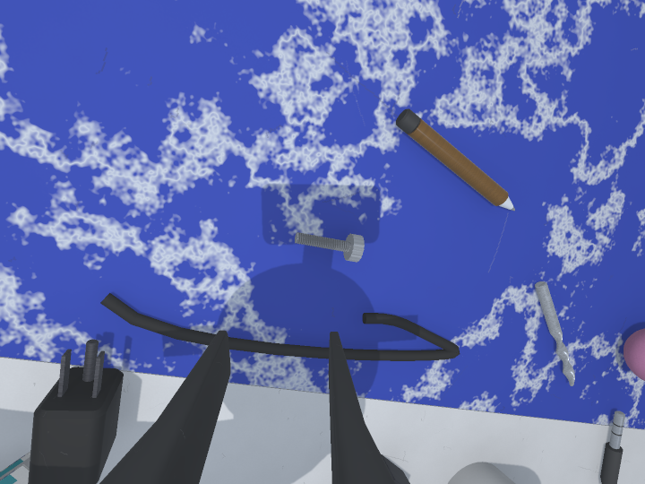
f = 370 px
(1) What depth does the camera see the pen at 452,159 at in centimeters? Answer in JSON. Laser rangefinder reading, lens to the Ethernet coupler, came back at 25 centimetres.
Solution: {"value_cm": 19.8}
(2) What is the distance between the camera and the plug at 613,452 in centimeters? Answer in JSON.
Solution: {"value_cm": 28.2}
